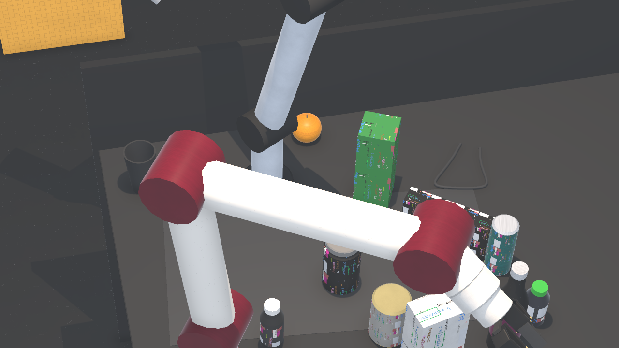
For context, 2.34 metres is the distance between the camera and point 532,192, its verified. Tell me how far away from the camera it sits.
2.34 metres.

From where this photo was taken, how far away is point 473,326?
About 2.14 metres.

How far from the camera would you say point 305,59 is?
About 2 metres.

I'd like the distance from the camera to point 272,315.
About 2.03 metres.

